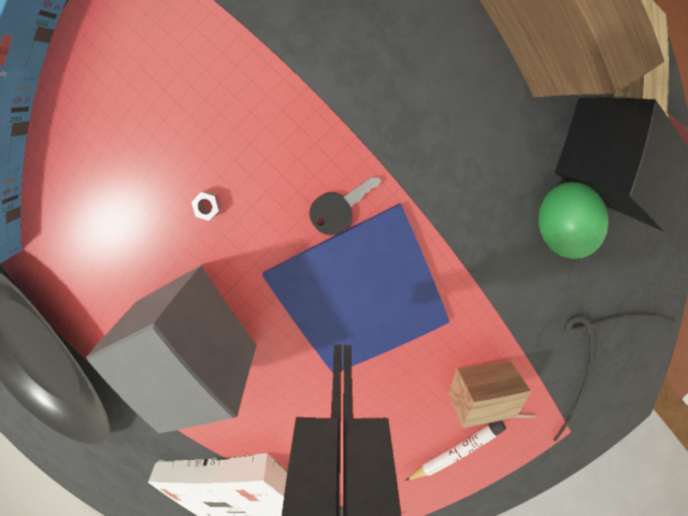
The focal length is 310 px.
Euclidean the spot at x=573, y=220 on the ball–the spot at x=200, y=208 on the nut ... 18.9 cm
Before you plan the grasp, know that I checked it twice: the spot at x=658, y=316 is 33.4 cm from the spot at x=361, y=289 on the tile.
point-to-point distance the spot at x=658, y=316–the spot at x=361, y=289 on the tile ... 33.4 cm
